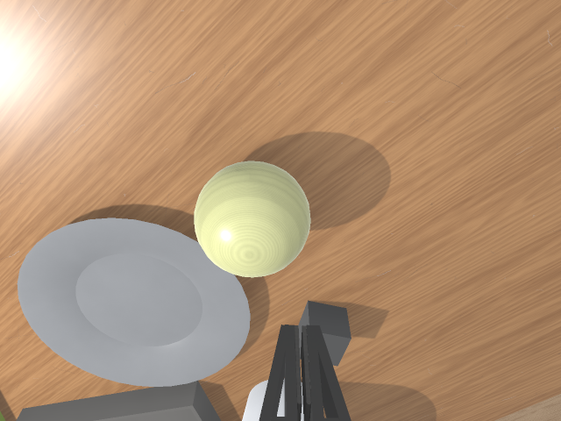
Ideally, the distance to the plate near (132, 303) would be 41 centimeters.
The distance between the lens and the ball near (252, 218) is 22.5 centimeters.
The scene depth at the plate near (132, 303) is 33.5 centimeters.
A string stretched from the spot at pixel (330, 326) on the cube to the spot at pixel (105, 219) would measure 16.9 centimeters.
